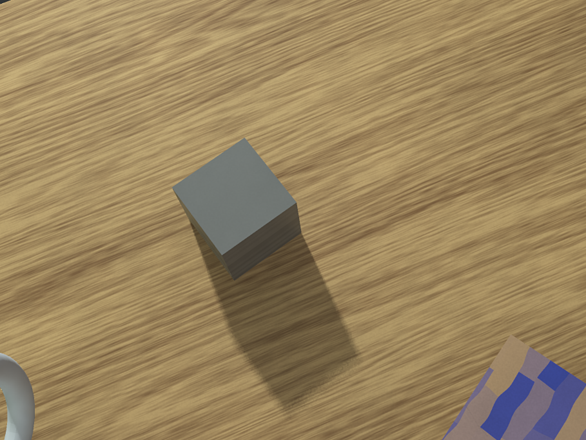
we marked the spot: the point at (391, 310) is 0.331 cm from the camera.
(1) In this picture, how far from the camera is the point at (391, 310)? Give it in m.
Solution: Roughly 0.331 m. The 0.331 cm figure must have the wrong number or unit.
